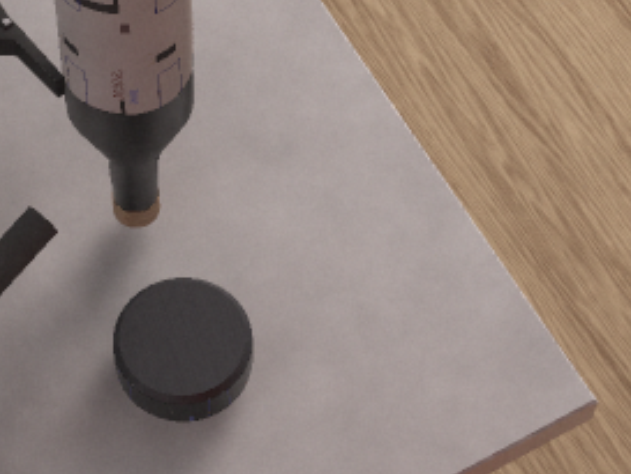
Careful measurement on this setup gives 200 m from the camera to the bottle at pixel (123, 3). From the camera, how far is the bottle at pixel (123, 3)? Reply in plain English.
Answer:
Roughly 1.188 m. The 200 m figure must have the wrong number or unit.
